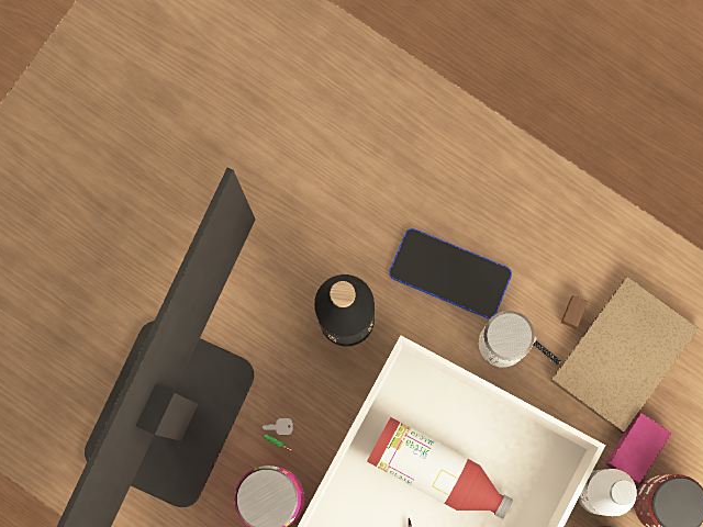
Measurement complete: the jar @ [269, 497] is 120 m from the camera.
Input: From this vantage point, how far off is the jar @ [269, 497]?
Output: Roughly 2.1 m. The 120 m figure must have the wrong number or unit.
